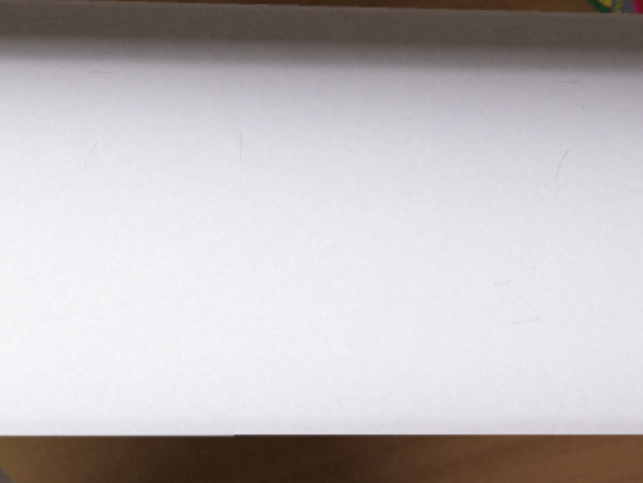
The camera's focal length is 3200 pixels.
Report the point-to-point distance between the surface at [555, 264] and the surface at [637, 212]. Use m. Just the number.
0.018
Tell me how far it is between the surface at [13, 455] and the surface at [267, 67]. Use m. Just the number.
0.556
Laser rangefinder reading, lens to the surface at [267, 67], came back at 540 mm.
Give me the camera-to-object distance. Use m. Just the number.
0.54
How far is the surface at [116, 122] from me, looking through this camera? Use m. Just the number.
0.529
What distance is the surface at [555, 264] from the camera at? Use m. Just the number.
0.541
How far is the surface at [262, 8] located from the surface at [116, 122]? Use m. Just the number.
0.048
